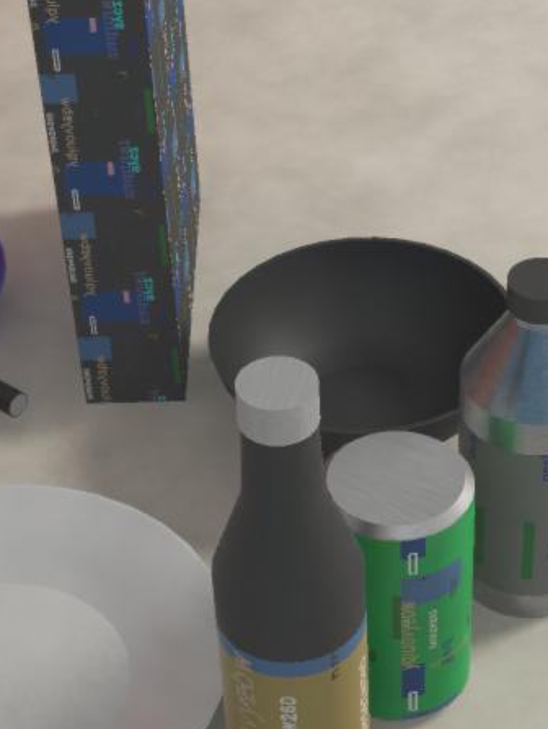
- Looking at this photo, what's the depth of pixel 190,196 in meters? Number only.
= 1.133
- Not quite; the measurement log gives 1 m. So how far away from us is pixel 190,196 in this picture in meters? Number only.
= 1
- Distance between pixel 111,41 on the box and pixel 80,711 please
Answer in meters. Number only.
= 0.27
